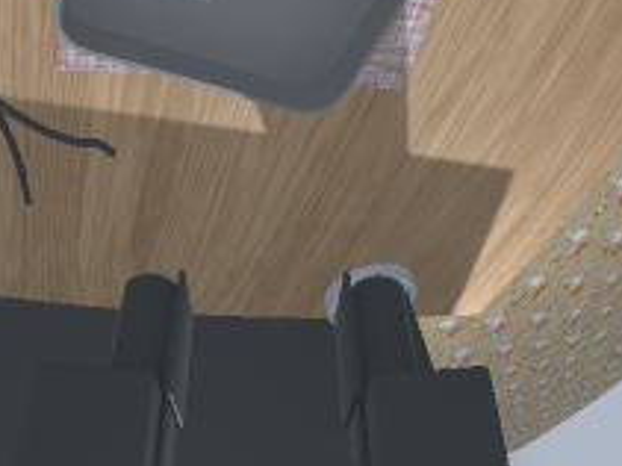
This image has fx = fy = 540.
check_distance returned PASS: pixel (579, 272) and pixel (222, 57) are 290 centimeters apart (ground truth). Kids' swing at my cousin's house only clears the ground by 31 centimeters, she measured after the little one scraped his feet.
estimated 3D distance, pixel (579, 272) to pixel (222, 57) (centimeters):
290
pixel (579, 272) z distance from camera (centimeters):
278.2
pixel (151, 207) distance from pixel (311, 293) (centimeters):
23.8
